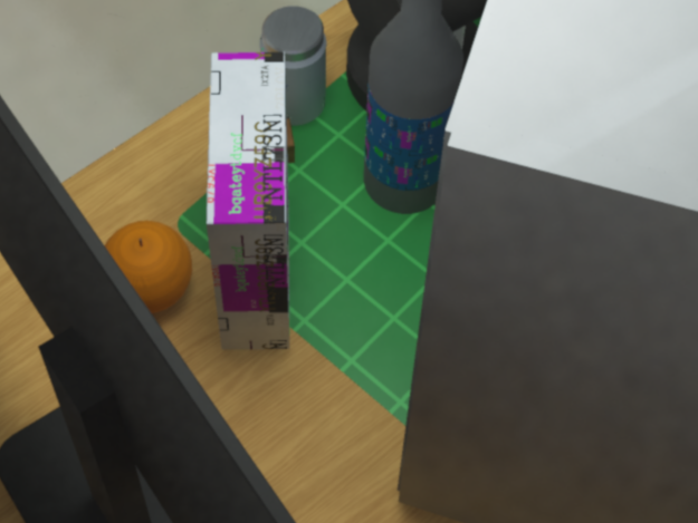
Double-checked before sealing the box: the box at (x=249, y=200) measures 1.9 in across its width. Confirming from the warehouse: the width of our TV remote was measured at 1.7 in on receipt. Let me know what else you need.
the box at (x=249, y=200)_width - 1.9 in
